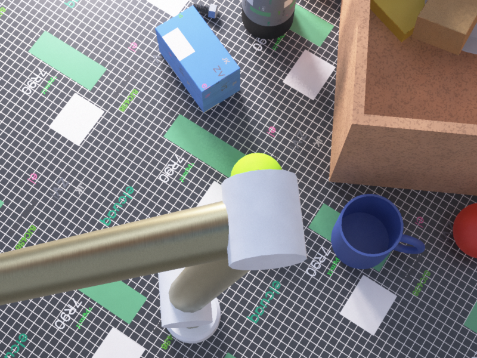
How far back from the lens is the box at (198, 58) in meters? 1.045 m
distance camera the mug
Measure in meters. 1.049 m
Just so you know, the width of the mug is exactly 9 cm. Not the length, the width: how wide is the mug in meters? 0.09 m
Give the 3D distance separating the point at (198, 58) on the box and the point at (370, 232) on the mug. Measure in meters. 0.297 m
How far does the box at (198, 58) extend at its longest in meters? 0.12 m
